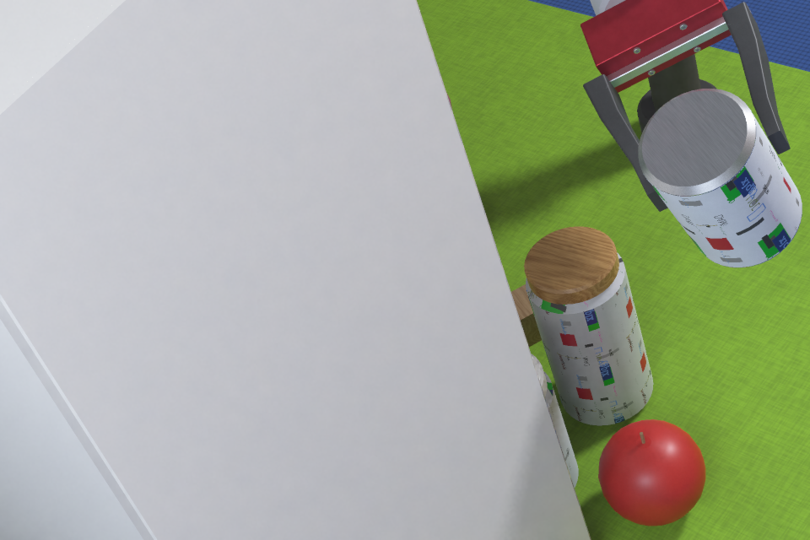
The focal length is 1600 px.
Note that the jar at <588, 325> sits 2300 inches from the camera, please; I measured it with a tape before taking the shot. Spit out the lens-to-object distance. Roughly 45 inches. The 2300 inches figure must have the wrong number or unit.
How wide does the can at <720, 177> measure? 2.9 inches.
